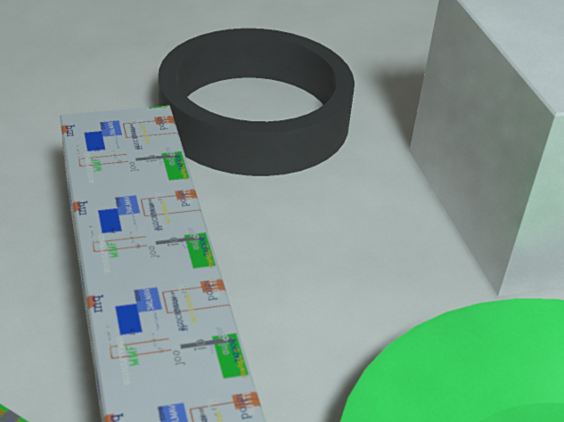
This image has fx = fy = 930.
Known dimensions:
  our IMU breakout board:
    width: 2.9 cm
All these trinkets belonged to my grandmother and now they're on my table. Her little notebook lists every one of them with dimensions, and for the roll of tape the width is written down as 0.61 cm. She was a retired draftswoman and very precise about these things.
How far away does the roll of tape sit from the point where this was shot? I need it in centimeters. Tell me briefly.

The depth is 40.8 cm.

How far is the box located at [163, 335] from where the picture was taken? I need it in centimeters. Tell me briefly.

The depth is 29.4 cm.

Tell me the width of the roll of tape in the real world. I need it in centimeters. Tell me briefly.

That 0.61 cm doesn't fit this picture. I'd estimate 8.9 cm.

